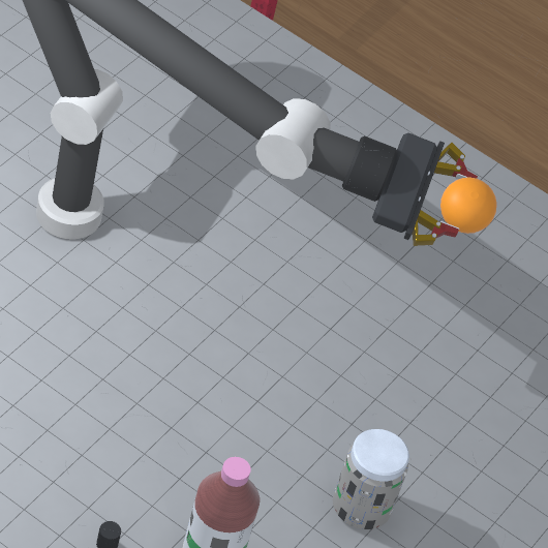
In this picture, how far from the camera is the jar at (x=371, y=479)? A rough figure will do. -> 255 cm
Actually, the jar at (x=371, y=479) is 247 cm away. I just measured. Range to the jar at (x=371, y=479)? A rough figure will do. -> 247 cm
